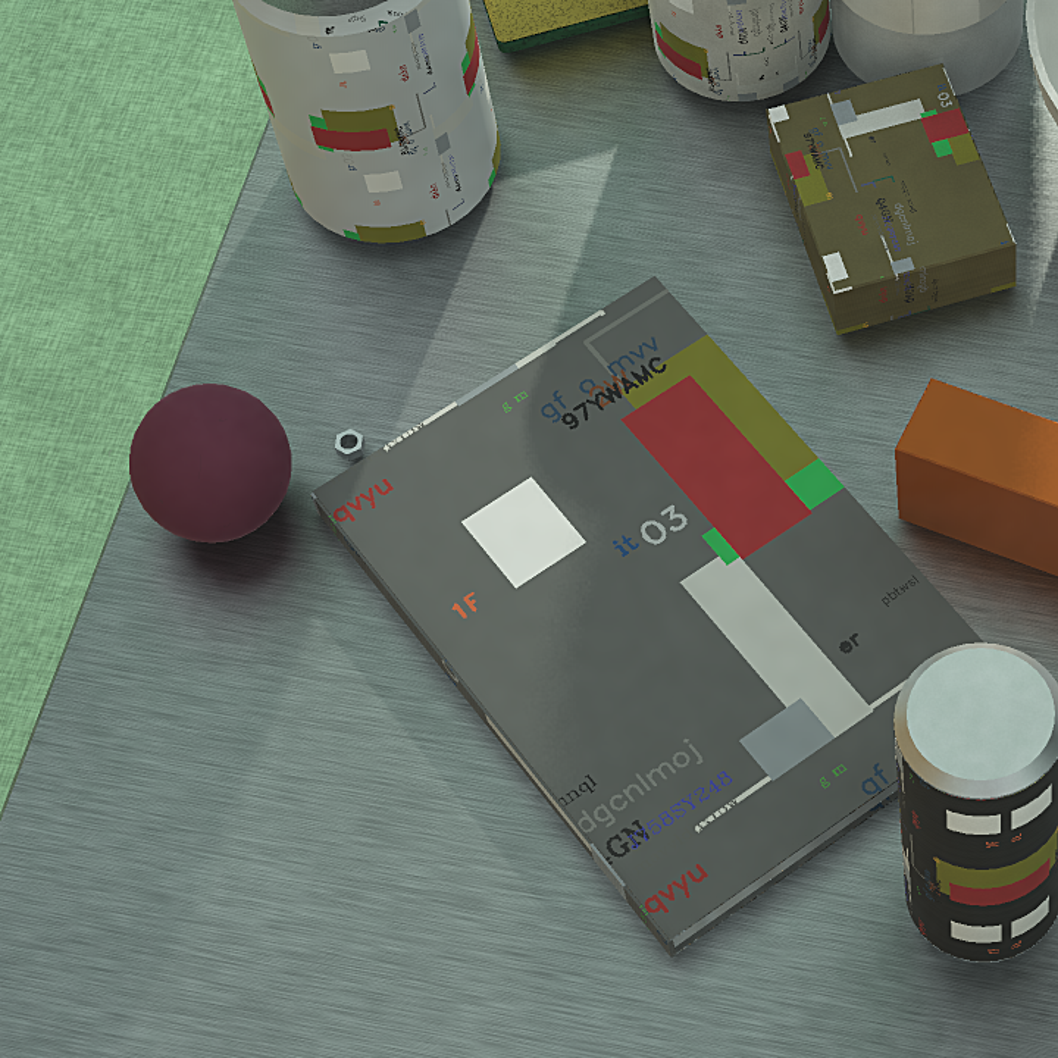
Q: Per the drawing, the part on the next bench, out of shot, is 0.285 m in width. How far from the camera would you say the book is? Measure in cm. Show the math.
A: Physical span ≈ 15.4 cm
Edges: (494, 732), (826, 468)
Span in pixels = √((826 - 494)² + (732 - 468)²) = 424 px
Focal length ≈ 3250 px
Distance = focal length × physical span / span in pixels = 3250 × 15.4 / 424 = 118.0 cm
